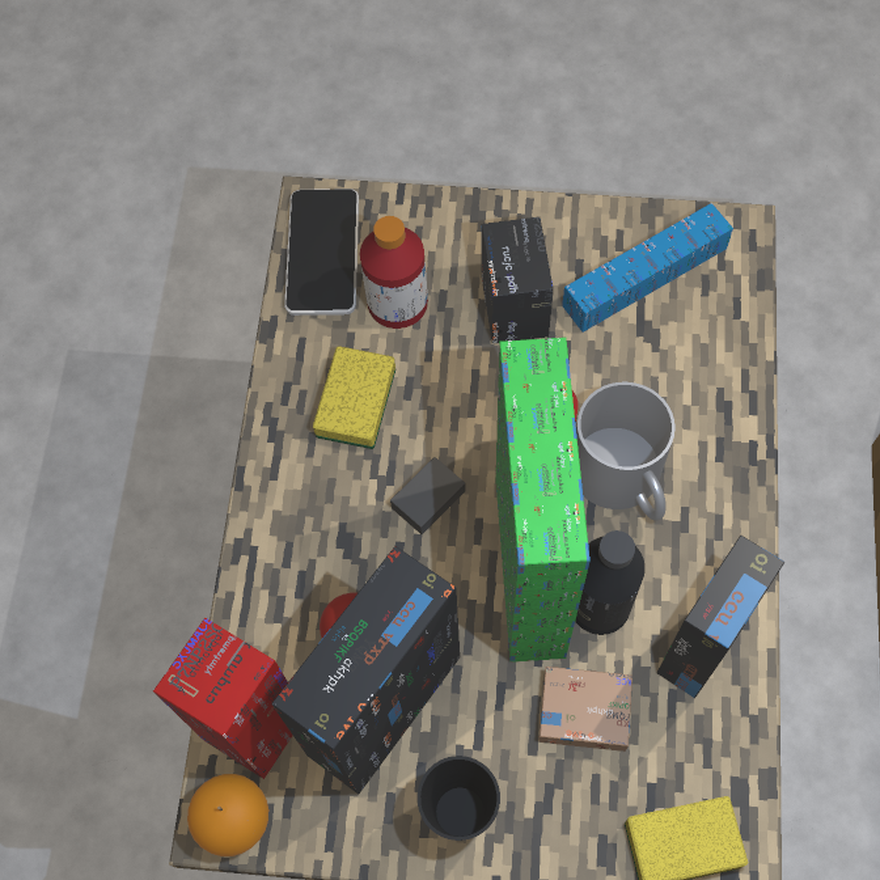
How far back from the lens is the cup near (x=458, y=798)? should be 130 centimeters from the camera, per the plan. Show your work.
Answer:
Physical size ≈ 7.1 cm
Edges: (418, 798), (499, 798)
Size in the image = 499 - 418 = 81 px
Focal length ≈ 1260 px
Distance = focal length × physical size / size in the image = 1260 × 7.1 / 81 = 110.4 cm
